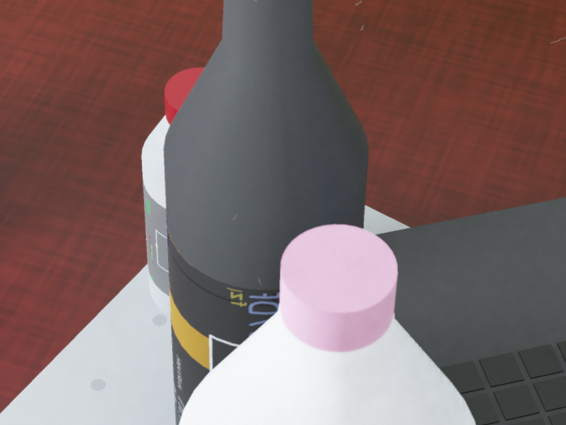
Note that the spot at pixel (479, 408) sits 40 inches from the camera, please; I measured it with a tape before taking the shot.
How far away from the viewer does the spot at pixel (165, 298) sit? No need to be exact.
42 inches
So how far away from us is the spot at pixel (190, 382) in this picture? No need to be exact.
36 inches
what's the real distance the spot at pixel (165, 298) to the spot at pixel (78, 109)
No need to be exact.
7 inches
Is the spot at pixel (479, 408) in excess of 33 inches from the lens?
yes
